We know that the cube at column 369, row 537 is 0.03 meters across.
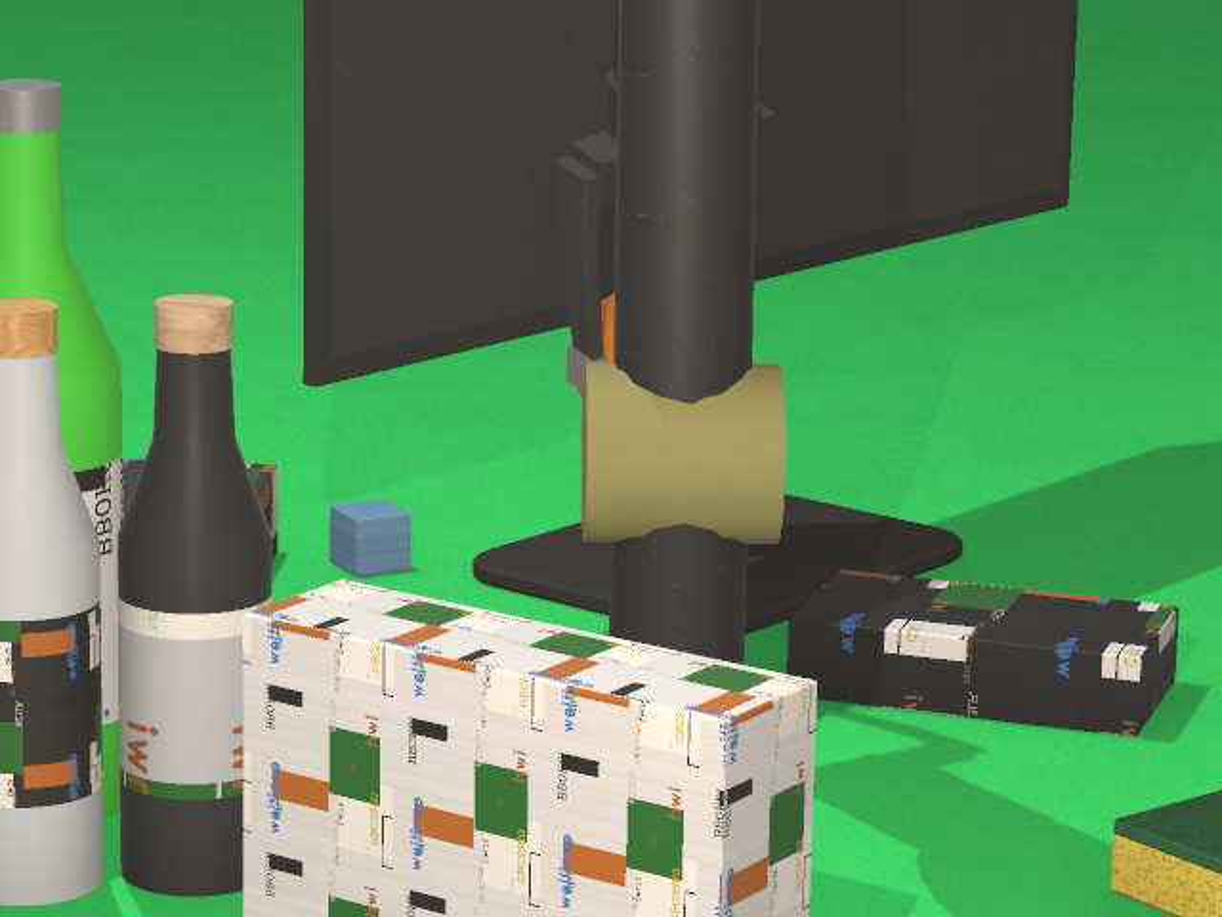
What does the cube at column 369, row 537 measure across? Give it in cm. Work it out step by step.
Physical size ≈ 3.0 cm (given)
There's nothing to calculate: the width is 3.0 cm.
